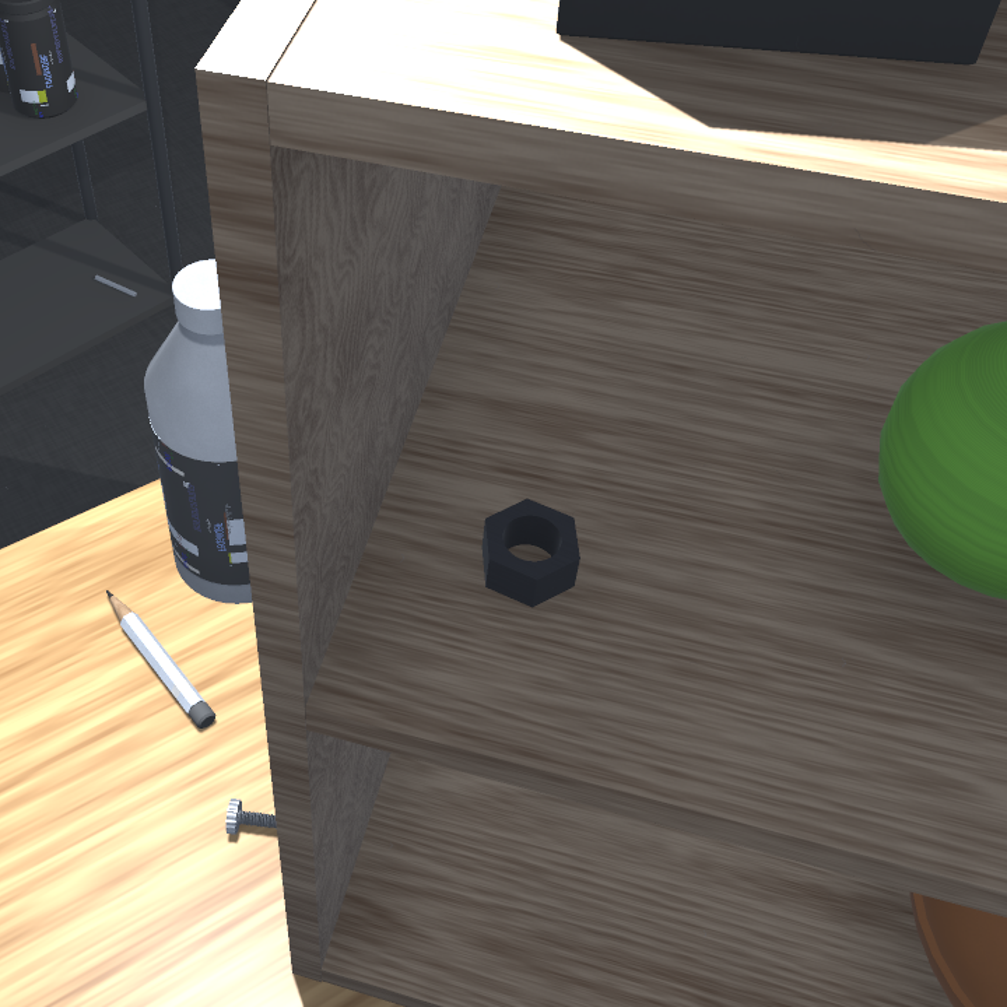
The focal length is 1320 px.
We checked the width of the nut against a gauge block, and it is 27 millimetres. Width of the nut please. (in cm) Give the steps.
Actual span ≈ 2.7 cm (your figure)
There's nothing to calculate: the width is 2.7 cm.
